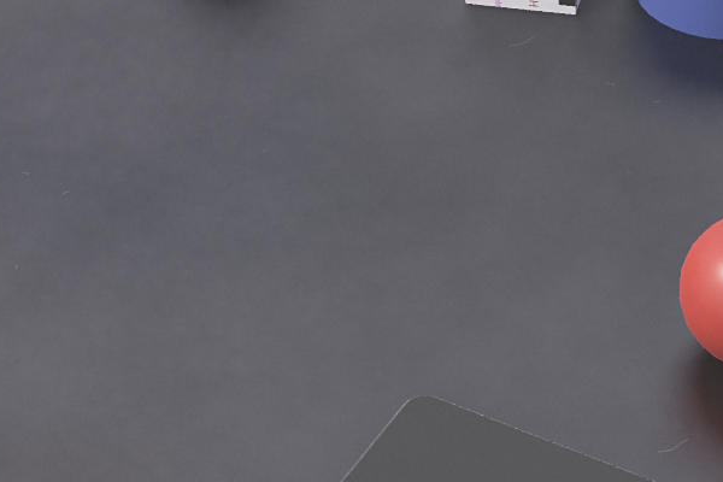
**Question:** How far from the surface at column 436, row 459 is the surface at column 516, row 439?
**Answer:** Just about 3.6 cm.

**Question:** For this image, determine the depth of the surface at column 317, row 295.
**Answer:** Around 116.3 cm.

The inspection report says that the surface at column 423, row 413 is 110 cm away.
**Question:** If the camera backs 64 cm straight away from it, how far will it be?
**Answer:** That would be 174 cm.

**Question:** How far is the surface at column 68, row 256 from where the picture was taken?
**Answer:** It's 120.7 cm away.

